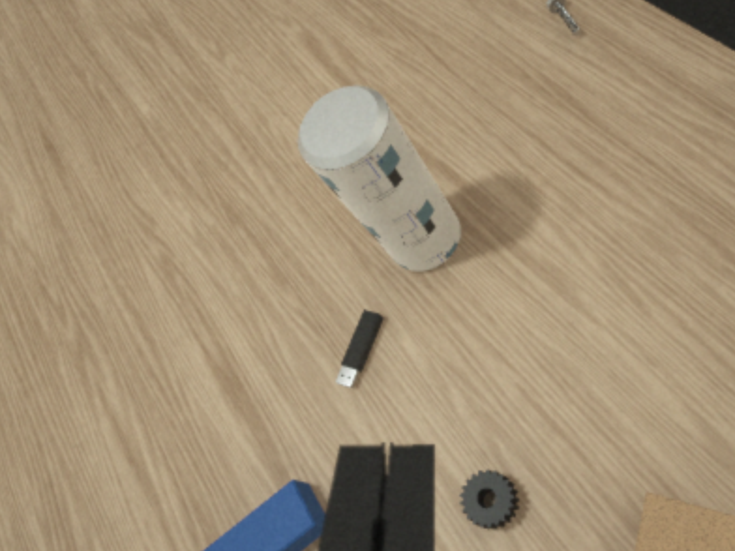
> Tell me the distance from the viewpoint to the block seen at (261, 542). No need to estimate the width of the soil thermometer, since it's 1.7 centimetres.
38.5 centimetres
